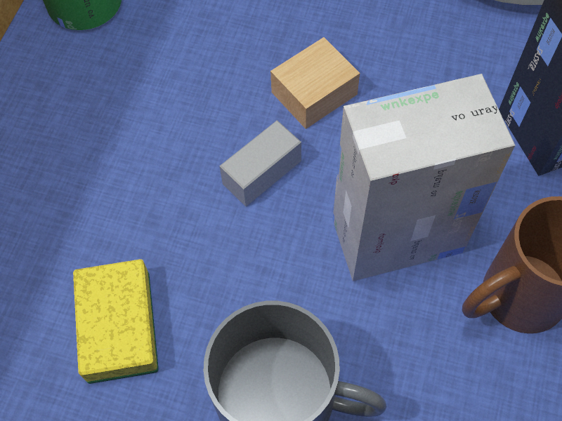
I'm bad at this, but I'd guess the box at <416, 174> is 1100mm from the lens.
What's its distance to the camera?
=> 496mm
